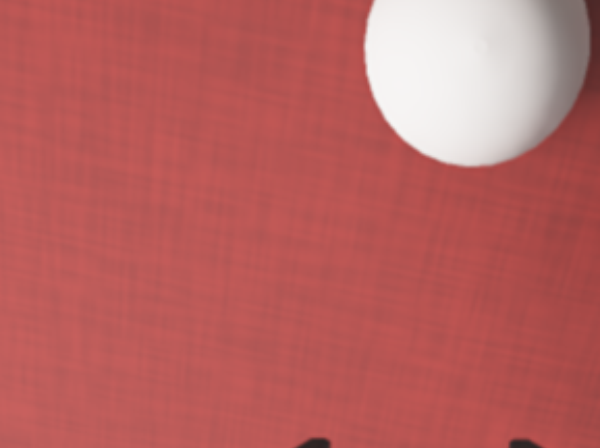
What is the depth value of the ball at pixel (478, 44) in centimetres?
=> 14.9
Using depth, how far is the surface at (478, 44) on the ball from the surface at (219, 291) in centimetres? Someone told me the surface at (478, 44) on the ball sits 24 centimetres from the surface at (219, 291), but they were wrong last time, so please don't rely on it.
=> 13.1
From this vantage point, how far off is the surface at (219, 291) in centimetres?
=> 24.1
